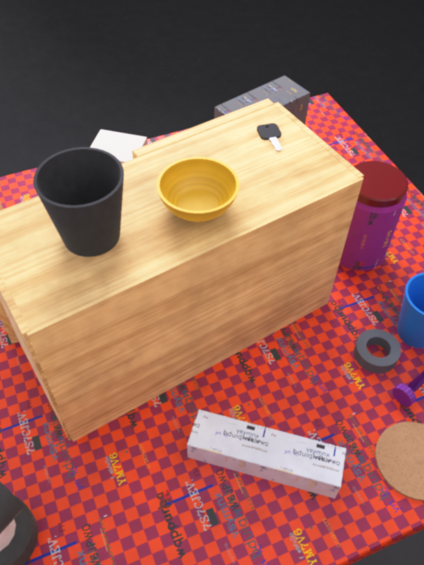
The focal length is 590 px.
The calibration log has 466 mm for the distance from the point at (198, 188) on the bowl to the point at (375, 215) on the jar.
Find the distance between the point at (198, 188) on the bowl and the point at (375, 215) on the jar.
466 mm
